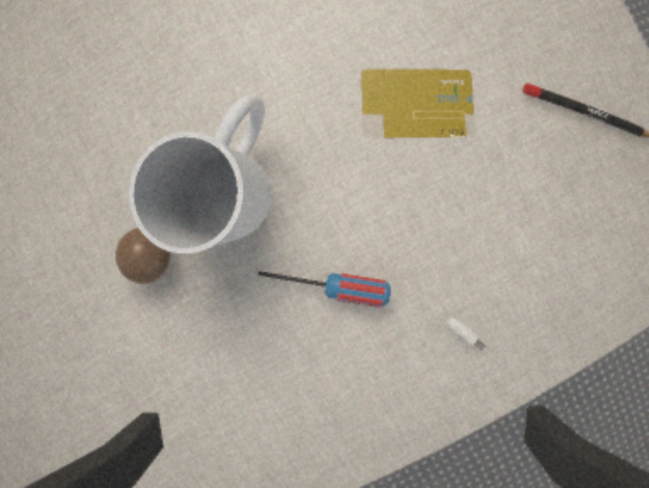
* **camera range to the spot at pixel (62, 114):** 37.4 cm
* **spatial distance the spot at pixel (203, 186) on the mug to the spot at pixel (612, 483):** 33.9 cm
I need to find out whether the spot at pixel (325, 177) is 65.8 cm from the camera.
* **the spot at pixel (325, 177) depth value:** 37 cm
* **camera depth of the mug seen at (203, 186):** 37 cm
